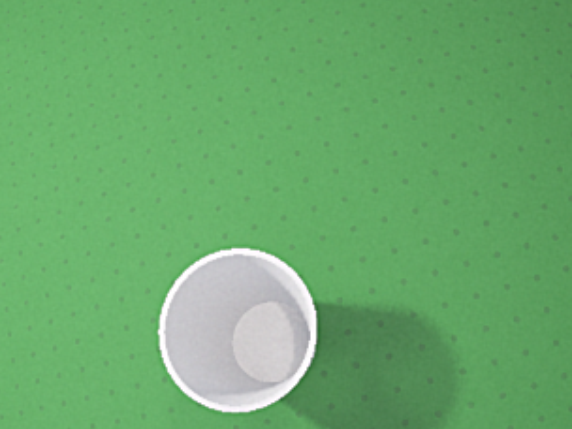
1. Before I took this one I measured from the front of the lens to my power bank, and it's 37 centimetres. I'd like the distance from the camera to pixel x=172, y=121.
45.6 centimetres.
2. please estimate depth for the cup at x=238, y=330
38.7 centimetres.
